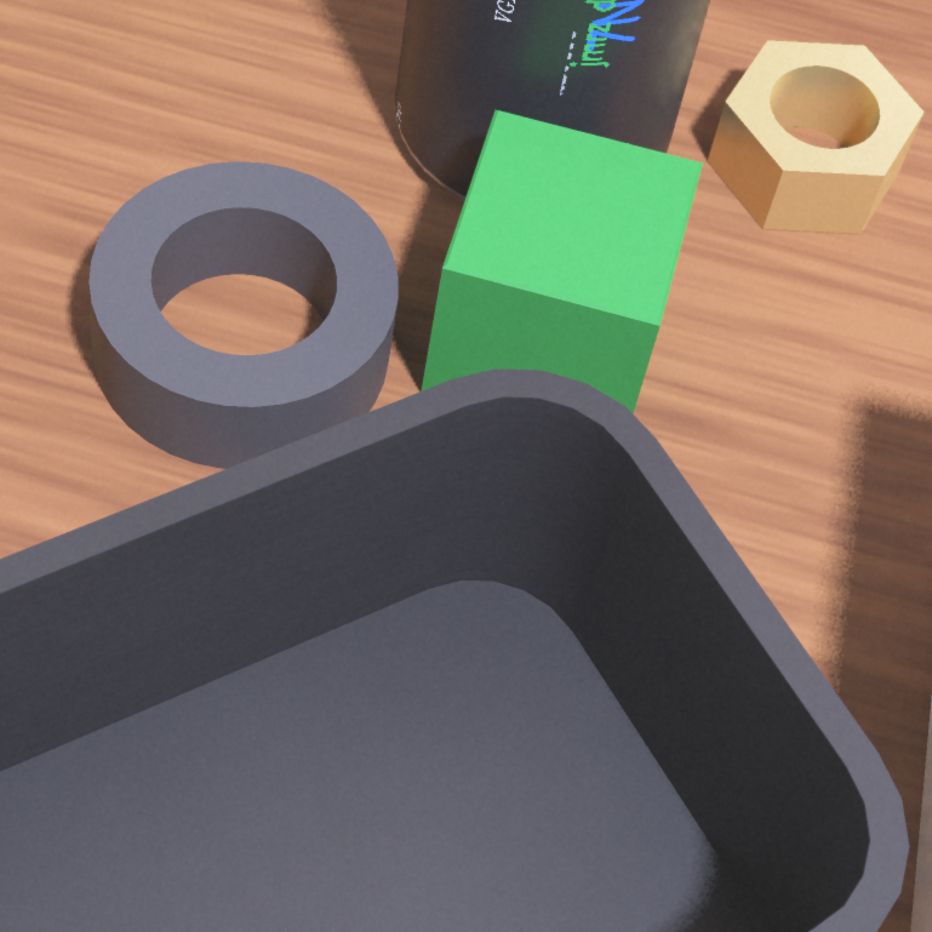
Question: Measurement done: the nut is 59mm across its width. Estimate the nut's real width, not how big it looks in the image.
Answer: 59mm

